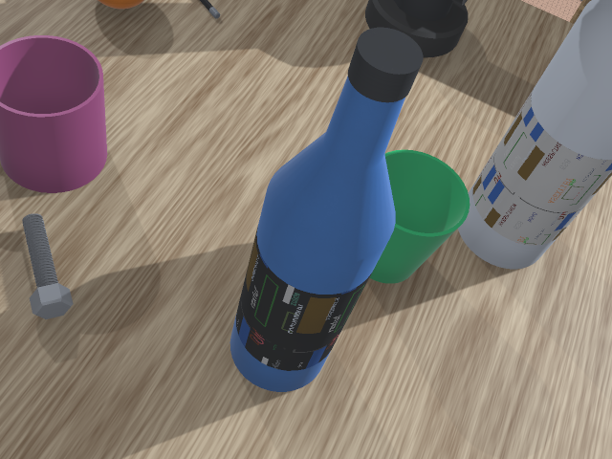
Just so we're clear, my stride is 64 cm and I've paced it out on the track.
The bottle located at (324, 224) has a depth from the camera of 37 cm.
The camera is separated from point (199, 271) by 57 cm.
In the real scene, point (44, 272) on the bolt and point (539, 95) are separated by 39 cm, point to point.
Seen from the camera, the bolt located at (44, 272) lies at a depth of 52 cm.
